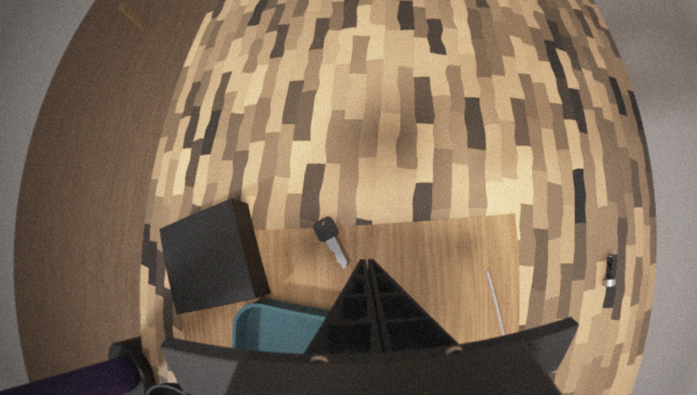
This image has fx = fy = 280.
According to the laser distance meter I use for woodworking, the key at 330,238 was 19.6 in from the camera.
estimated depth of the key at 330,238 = 19.6 in
